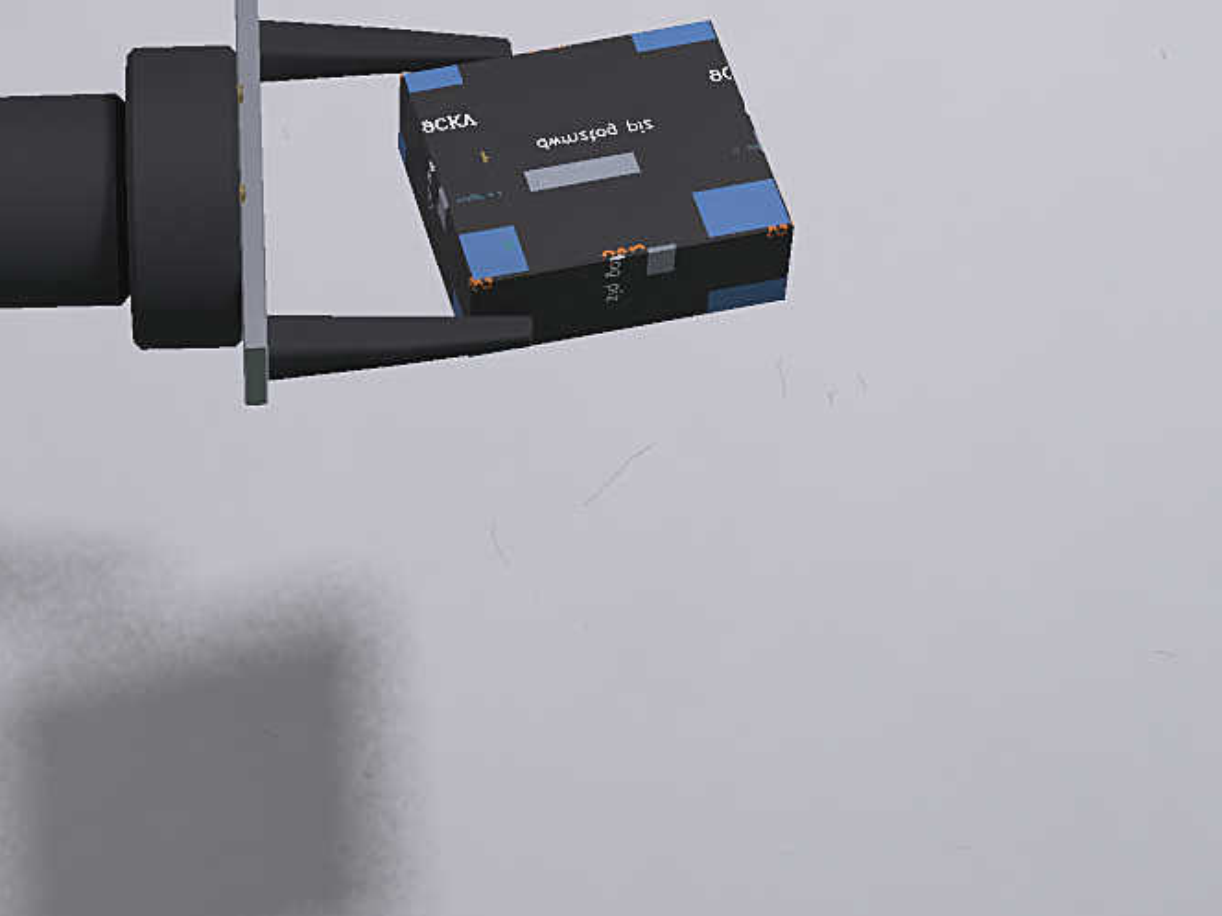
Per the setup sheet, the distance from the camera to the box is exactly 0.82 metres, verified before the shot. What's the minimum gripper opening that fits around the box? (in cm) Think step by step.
Distance from the camera ≈ 82.0 cm, as given
Edge pixels: (422, 218), (763, 156)
Span in pixels = √((763 − 422)² + (218 − 156)²) = 347 px
Focal length ≈ 4470 px
Actual span = distance from the camera × span in pixels ÷ focal length = 82.0 × 347 ÷ 4470 = 6.4 cm
